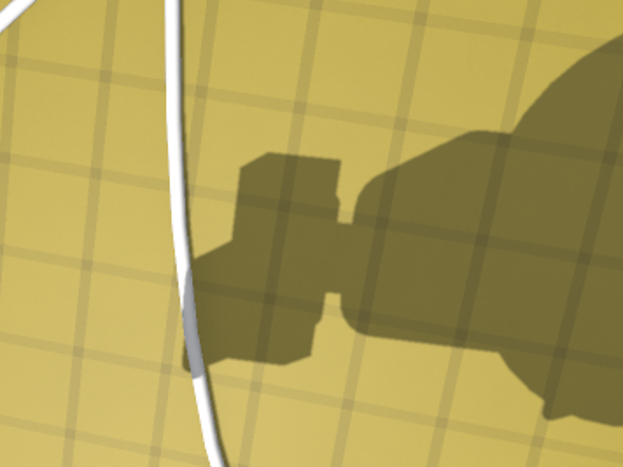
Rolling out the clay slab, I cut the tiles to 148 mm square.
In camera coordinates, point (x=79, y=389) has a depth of 180 mm.
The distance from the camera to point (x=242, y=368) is 175 mm.
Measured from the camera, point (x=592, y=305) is 166 mm away.
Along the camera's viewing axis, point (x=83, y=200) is 171 mm out.
